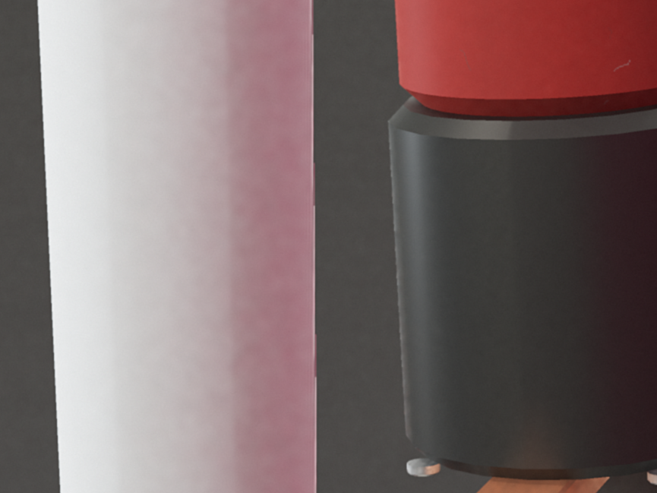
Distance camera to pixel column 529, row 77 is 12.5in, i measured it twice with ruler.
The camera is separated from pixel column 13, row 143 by 67.8in.
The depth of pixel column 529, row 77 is 12.5in.
